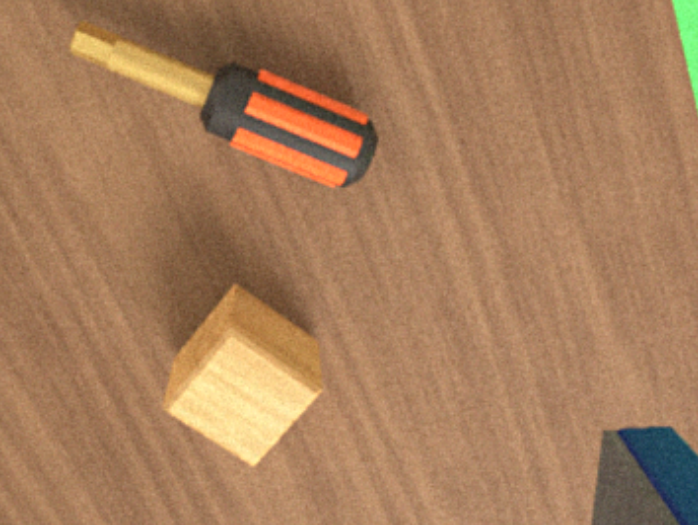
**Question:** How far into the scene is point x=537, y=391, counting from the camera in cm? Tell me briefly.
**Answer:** 26.8 cm from the camera.

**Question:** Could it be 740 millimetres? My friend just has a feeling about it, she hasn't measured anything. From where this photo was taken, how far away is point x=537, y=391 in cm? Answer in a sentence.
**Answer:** I'd say 26.8 cm.

